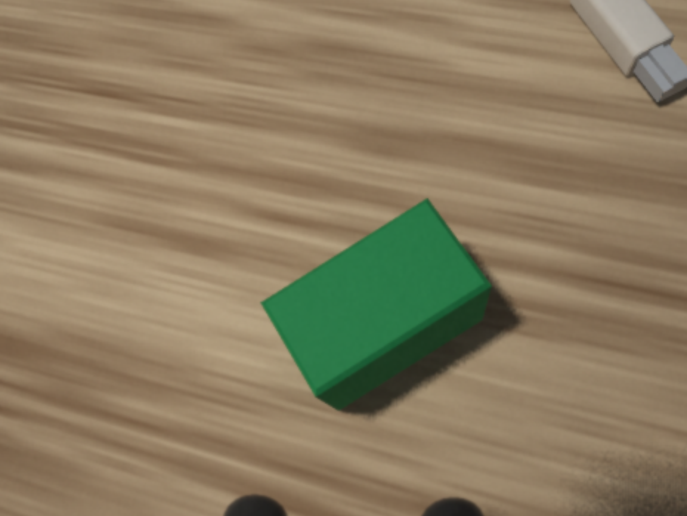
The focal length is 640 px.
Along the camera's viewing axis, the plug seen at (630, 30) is 22.5 centimeters out.
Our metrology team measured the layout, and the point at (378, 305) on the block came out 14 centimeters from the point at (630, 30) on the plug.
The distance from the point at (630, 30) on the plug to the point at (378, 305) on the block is 14 centimeters.
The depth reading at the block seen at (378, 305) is 18.1 centimeters.
